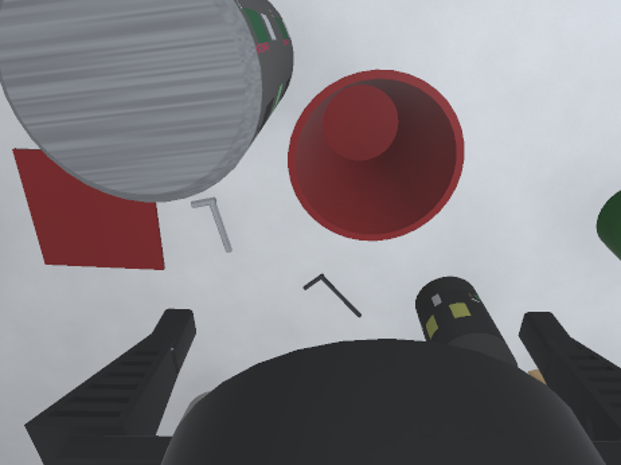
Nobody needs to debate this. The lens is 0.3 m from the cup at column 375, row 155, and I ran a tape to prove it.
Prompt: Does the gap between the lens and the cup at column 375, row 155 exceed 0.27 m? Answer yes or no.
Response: yes

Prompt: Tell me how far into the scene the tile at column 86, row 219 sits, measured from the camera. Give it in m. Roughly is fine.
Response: 0.34 m

